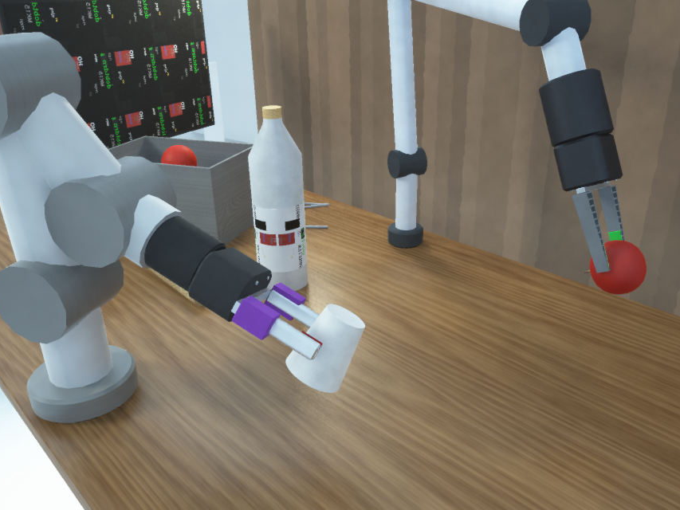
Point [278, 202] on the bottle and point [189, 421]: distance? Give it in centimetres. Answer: 38.5cm
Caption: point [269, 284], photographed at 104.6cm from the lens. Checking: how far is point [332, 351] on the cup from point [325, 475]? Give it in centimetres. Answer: 14.1cm
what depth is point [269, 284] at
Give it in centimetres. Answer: 104.6cm
